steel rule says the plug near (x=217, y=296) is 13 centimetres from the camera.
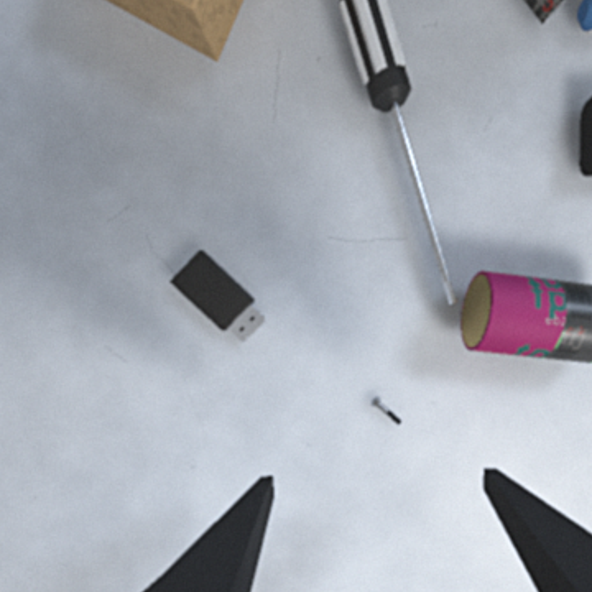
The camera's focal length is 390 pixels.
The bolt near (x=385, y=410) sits 13 centimetres from the camera.
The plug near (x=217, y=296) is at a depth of 13 centimetres.
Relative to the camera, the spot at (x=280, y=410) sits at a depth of 13 centimetres.
